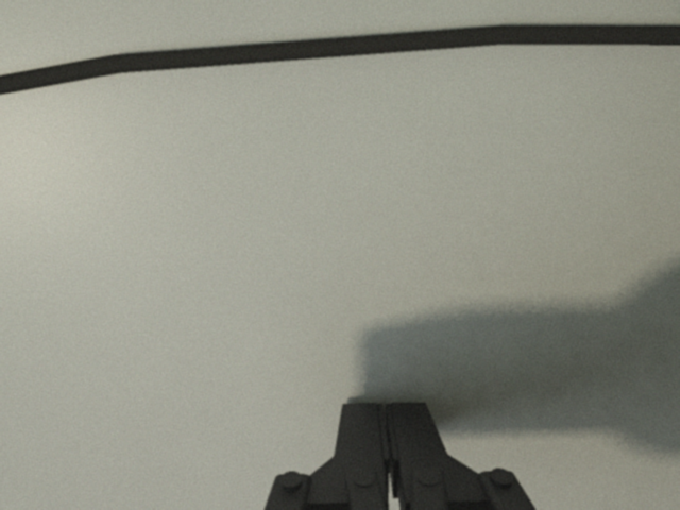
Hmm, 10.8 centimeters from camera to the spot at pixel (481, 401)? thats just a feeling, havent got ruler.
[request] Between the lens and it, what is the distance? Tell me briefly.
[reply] Close to 13.8 centimeters.
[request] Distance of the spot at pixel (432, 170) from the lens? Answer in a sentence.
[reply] It's 11.6 centimeters away.
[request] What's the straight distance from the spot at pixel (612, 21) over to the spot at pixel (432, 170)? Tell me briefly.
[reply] 4.6 centimeters
